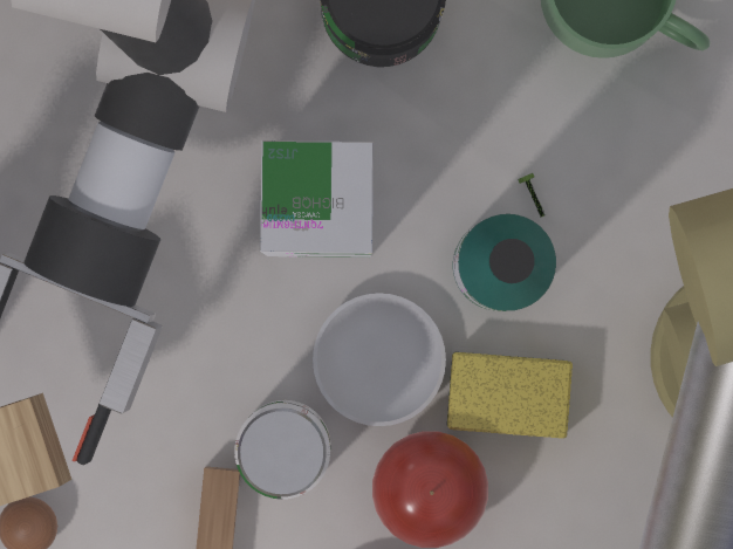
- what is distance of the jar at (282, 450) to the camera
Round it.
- Approximately 223 cm.
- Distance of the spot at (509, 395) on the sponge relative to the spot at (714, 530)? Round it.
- Approximately 27 cm.
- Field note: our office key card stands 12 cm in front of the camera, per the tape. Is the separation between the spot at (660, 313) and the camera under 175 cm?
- No.
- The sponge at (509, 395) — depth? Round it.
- Approximately 231 cm.
